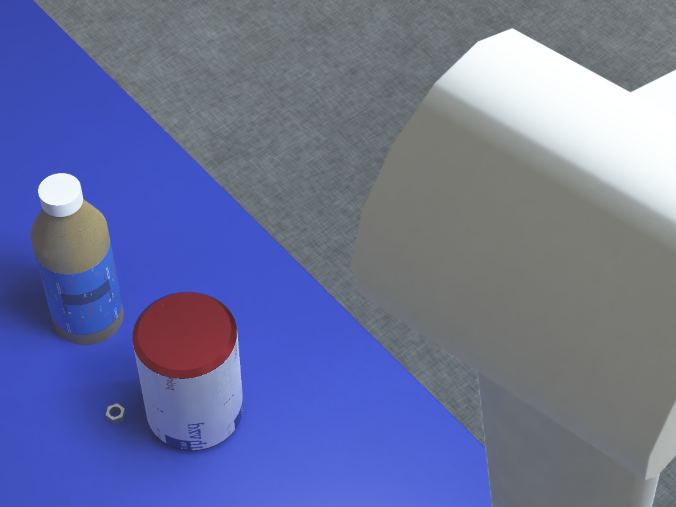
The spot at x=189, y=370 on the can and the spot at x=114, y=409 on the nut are 13 cm apart.
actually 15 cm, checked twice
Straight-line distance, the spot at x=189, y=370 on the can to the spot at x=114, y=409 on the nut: 15 cm.
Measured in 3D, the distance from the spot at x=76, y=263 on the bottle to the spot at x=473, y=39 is 194.2 cm.
